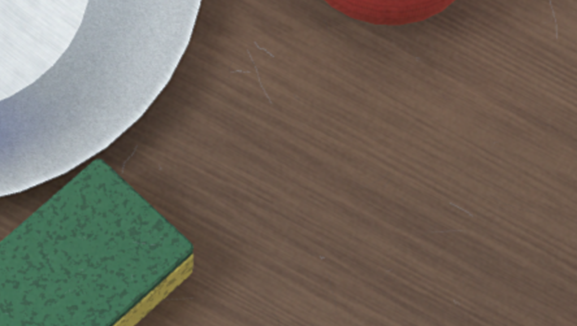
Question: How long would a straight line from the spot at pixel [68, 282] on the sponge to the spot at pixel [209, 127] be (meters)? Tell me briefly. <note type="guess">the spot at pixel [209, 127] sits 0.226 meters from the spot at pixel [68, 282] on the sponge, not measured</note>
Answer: They're about 0.104 meters apart.

